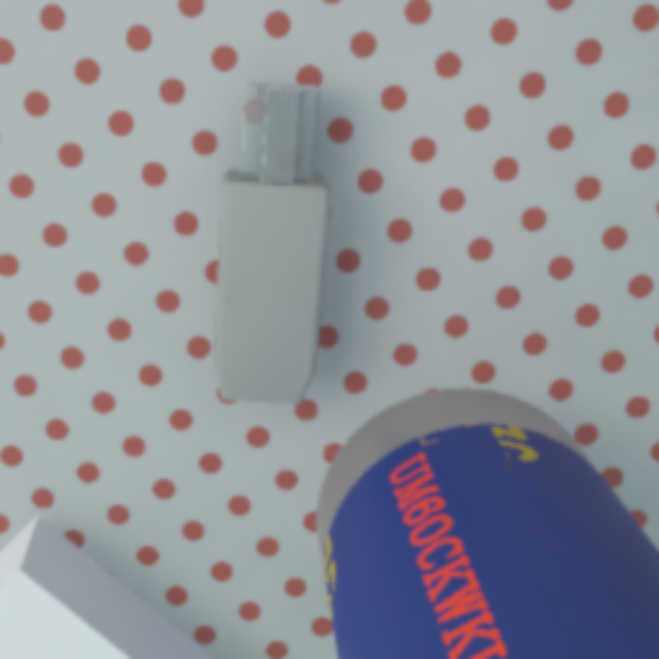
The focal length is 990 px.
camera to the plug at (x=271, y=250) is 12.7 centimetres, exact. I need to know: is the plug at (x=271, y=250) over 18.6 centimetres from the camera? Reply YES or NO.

NO.

